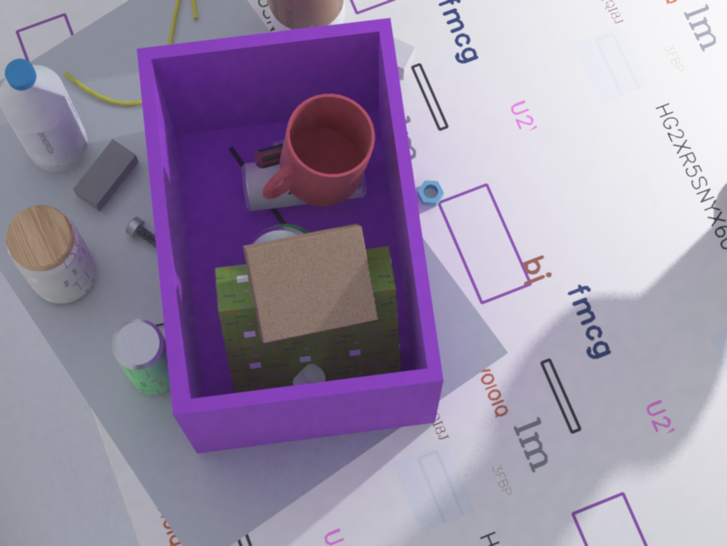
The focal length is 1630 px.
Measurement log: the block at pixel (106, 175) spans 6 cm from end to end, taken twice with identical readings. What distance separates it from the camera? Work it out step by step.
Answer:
Physical span = 6.0 cm, as given
Opposite edges: (85, 201), (126, 148)
Span in the image = sqrt((126 - 85)^2 + (201 - 148)^2) = 67 px
Depth = focal length * physical span / span in the image = 1630 * 6.0 / 67 = 146.0 cm
